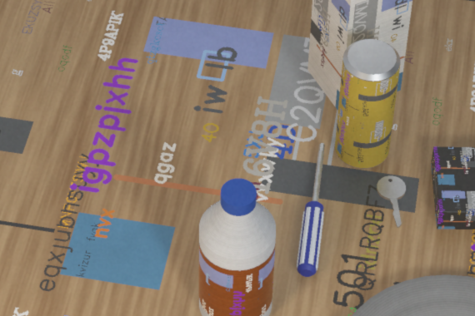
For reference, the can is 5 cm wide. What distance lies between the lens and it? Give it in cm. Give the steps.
Real size ≈ 5.0 cm (your figure)
Endpoints: (339, 101), (394, 106)
Size in pixels = √((394 - 339)² + (106 - 101)²) = 55 px
Focal length ≈ 1650 px
Distance from the camera = focal length × real size / size in pixels = 1650 × 5.0 / 55 = 150.0 cm
